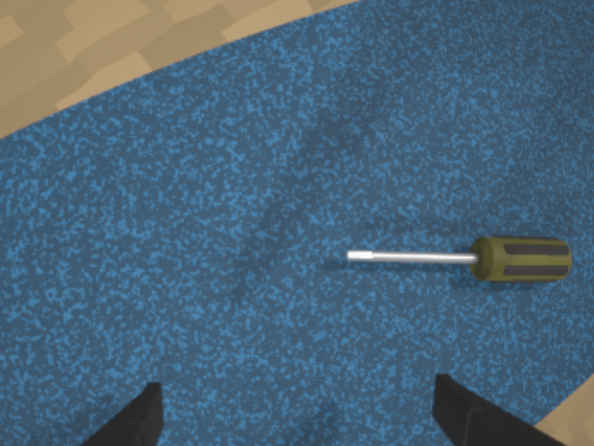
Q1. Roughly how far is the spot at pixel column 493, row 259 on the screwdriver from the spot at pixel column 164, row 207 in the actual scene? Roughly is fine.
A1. around 14 cm

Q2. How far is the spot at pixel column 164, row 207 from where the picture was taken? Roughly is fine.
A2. around 19 cm

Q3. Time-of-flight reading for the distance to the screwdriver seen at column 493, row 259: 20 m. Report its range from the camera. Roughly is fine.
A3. About 20 cm, going by the photo. Is 20 m a typo?

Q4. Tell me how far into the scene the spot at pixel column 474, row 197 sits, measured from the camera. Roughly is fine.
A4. around 23 cm

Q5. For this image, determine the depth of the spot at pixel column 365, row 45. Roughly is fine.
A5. around 23 cm

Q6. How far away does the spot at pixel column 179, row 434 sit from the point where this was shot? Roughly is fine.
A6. around 18 cm

